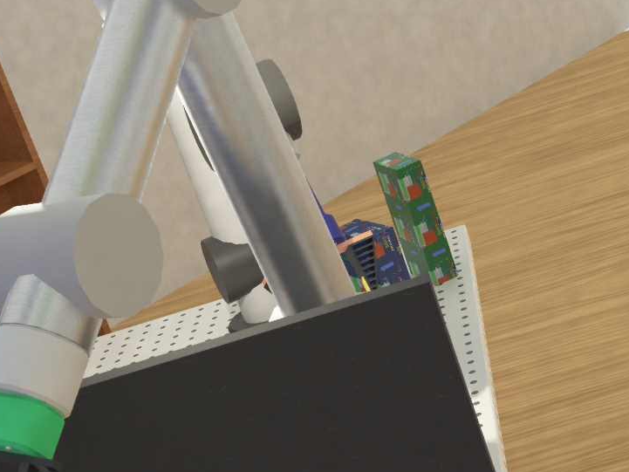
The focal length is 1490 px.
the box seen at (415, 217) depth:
1.993 metres
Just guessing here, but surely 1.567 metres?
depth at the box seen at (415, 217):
1.993 metres
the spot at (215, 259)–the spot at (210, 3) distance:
0.727 metres
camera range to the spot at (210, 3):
1.284 metres
